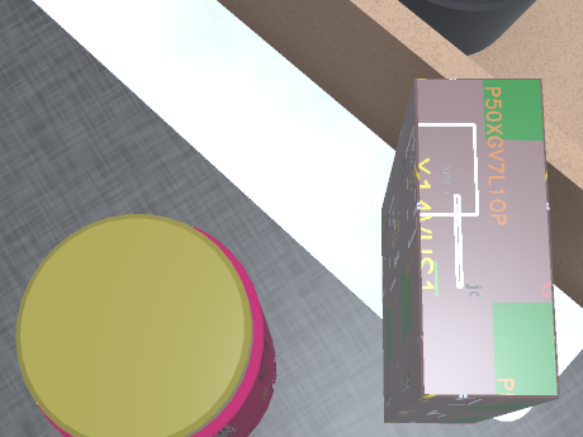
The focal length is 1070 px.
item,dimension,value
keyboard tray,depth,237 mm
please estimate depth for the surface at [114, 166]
500 mm.
